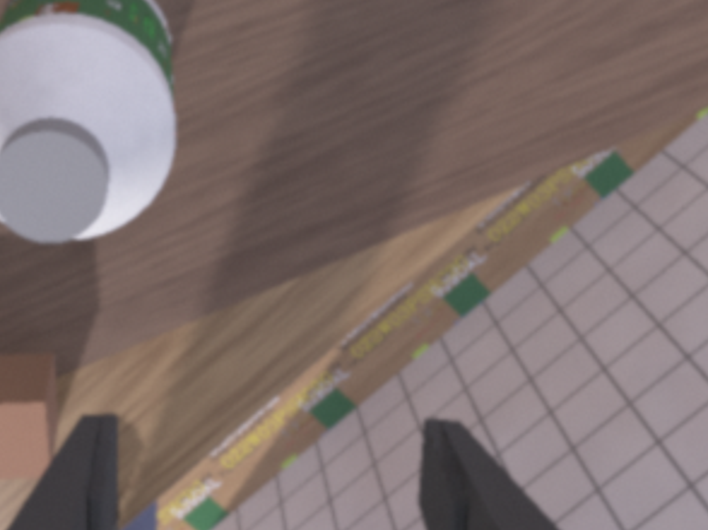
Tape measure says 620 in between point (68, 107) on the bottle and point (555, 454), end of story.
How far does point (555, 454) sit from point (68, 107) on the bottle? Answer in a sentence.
I think there's been a mix-up: it looks like 27.8 in, not 620 in.

